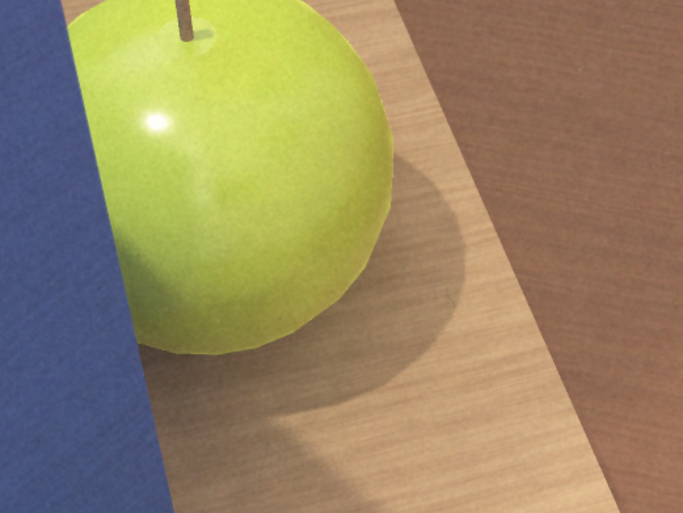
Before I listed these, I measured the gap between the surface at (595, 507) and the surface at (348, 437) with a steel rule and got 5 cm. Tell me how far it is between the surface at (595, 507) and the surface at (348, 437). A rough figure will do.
5 cm
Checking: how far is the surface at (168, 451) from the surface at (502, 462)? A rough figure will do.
approximately 7 cm
